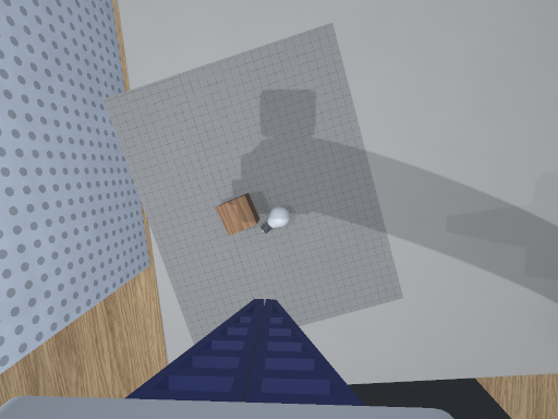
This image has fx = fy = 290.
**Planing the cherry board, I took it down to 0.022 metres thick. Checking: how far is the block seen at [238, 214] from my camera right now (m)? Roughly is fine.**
0.34

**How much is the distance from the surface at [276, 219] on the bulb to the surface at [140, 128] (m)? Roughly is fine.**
0.21

